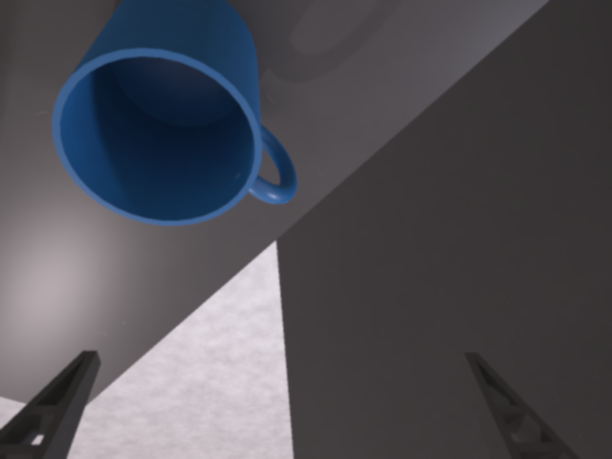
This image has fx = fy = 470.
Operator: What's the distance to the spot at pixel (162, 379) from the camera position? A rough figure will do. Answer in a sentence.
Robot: Along the camera's viewing axis, the spot at pixel (162, 379) is 177 centimetres out.
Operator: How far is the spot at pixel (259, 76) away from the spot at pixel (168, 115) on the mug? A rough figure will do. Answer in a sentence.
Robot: The direct distance between the spot at pixel (168, 115) on the mug and the spot at pixel (259, 76) works out to 6 centimetres.
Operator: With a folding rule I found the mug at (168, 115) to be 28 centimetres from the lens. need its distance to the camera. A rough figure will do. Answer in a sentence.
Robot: The mug at (168, 115) sits 28 centimetres from the camera.
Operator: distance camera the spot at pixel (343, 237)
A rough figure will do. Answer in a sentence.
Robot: The distance between the lens and the spot at pixel (343, 237) is 88 centimetres.
